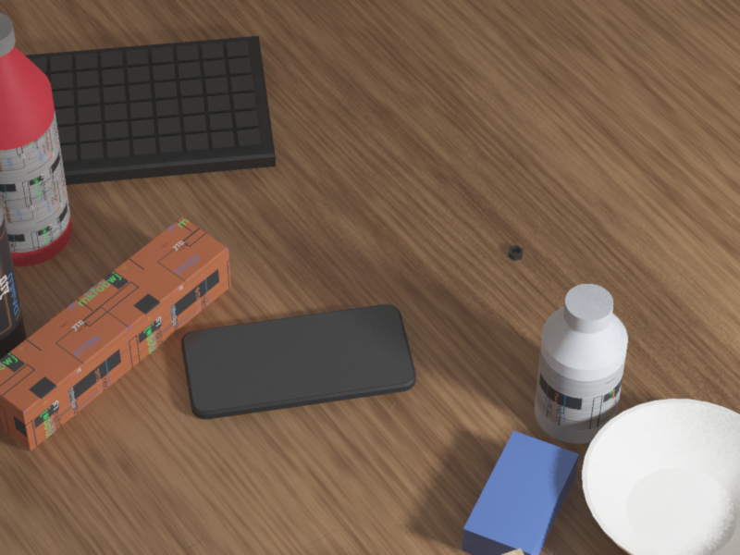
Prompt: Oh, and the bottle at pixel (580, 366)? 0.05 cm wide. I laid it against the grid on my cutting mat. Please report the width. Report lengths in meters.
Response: Roughly 0.05 metres. The 0.05 cm figure must have the wrong number or unit.

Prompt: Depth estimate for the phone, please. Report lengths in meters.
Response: 1.42 metres.

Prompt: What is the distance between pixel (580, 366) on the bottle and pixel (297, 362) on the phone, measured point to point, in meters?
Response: 0.2 metres.

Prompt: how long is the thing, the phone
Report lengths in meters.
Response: 0.15 metres.

